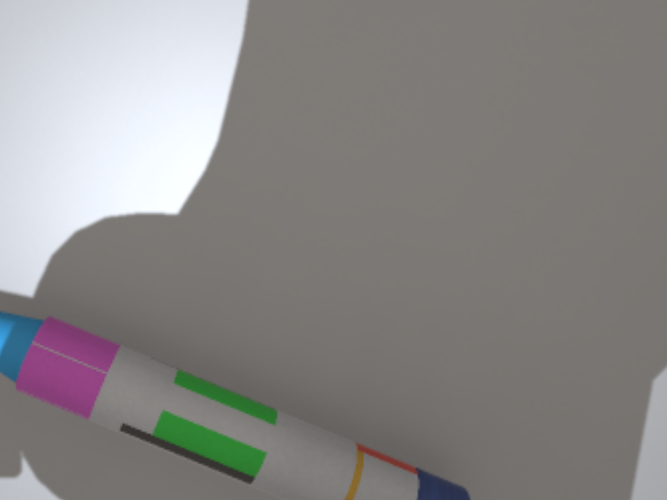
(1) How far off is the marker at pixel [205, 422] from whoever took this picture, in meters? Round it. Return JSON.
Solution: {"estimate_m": 0.12}
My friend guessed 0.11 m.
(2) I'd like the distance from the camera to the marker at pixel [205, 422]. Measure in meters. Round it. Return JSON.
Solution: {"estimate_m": 0.12}
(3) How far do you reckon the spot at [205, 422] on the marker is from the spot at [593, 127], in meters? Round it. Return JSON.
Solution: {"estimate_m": 0.08}
